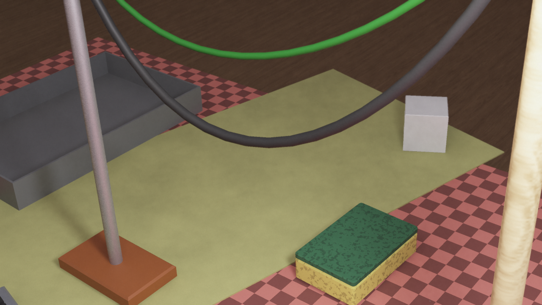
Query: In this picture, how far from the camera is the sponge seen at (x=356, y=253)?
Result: 72.2 cm
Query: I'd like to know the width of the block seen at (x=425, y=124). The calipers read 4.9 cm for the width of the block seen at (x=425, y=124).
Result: 4.9 cm
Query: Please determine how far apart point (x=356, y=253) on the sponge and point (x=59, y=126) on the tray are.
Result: 45.7 cm
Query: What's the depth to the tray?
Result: 99.9 cm
